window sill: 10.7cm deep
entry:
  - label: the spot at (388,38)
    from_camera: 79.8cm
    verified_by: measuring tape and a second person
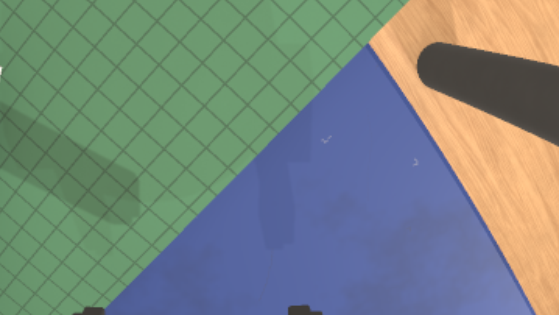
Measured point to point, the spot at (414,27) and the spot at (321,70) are 71.1cm apart.
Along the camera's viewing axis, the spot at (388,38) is 79.8cm out.
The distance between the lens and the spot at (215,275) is 15.9cm.
